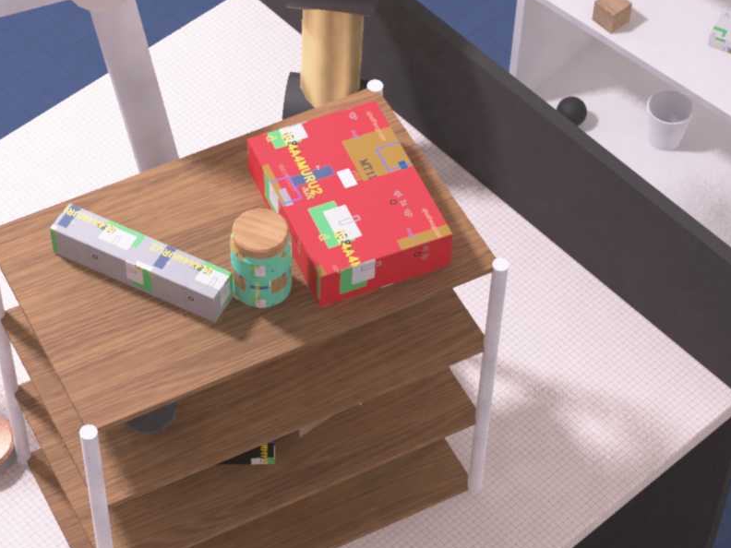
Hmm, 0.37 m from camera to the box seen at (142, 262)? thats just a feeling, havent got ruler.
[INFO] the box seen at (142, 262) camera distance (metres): 2.29
